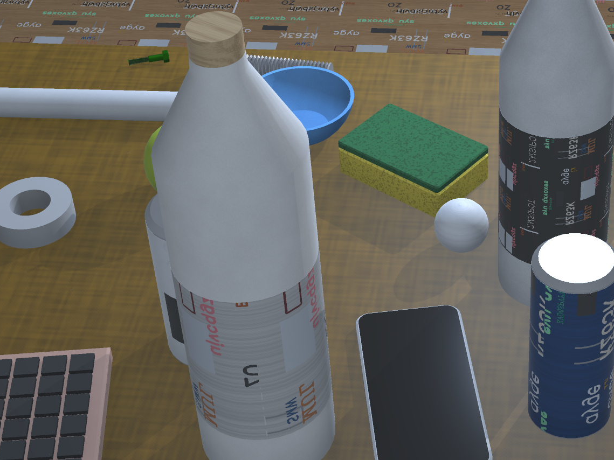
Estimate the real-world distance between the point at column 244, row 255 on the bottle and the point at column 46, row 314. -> About 304 millimeters
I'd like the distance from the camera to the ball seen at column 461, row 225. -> About 1083 millimeters
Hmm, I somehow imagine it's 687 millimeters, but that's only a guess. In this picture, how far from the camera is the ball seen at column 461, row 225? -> About 1083 millimeters
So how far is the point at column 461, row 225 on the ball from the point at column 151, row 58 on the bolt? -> About 379 millimeters
